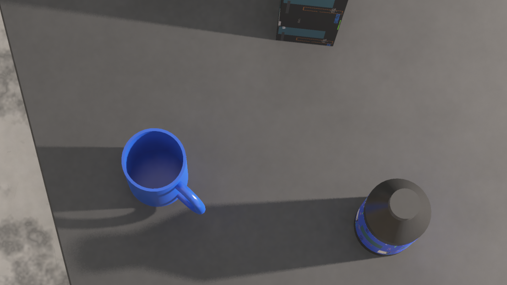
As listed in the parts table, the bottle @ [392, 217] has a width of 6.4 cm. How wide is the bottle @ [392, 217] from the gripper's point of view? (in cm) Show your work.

True span ≈ 6.4 cm (as stated)
Answer: 6.4 cm
